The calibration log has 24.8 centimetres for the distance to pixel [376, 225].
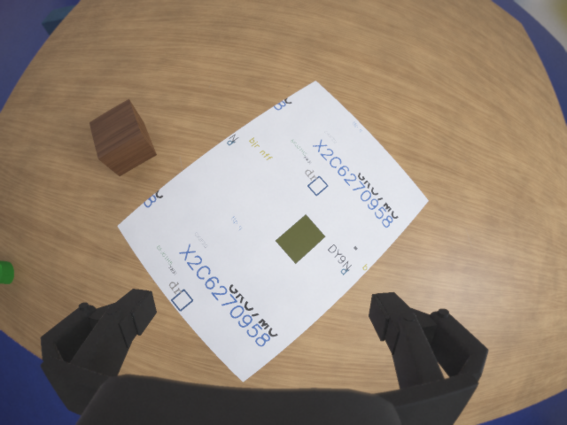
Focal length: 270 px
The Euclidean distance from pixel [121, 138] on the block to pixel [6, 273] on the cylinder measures 21 centimetres.
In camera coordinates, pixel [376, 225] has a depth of 24.8 centimetres.
